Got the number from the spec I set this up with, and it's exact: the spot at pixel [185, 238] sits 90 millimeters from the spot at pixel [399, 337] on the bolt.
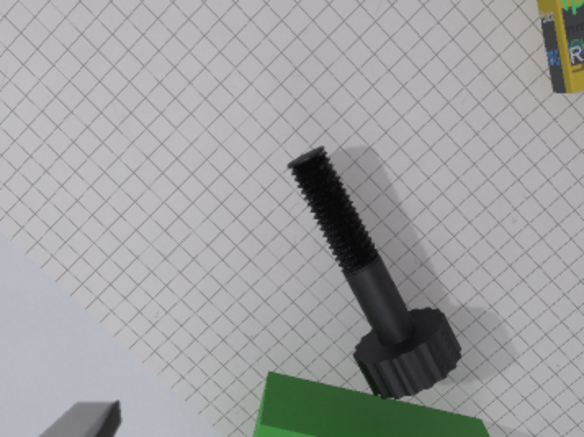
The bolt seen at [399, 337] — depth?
~230 millimeters
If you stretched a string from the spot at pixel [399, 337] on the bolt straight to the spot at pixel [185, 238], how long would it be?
90 millimeters
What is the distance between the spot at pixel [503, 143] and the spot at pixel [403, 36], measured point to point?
~54 millimeters
